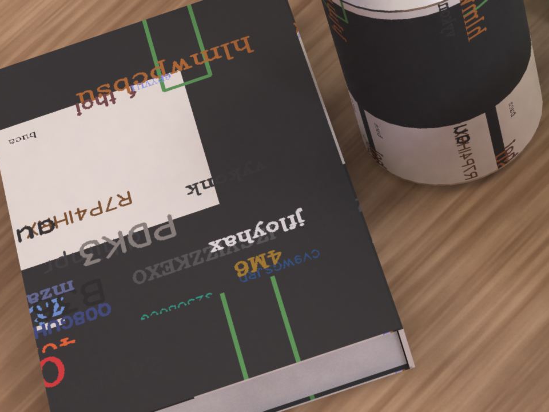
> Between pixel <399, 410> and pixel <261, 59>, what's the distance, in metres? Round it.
0.17 metres
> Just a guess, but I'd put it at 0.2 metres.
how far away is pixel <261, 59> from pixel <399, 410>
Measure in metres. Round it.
0.17 metres
